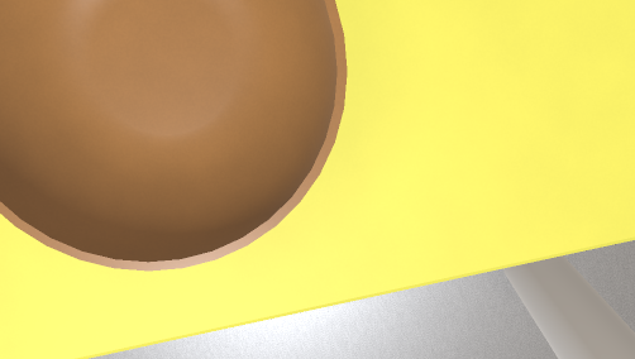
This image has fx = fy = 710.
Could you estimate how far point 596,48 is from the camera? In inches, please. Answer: 9.5 inches
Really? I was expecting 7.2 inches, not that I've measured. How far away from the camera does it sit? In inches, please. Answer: 9.5 inches
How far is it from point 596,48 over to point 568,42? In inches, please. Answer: 0.4 inches
